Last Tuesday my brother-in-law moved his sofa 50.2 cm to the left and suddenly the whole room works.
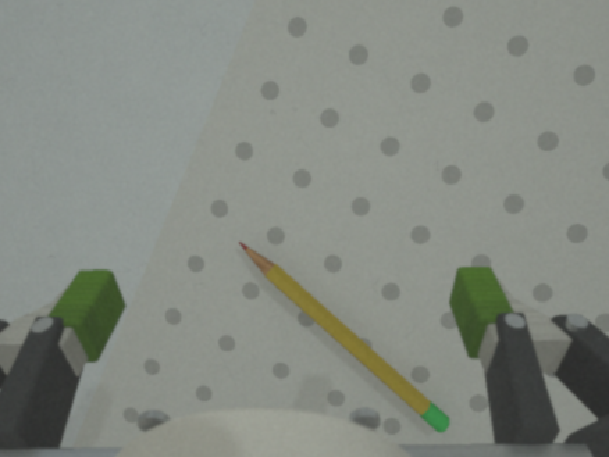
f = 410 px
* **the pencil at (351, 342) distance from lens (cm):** 20.7
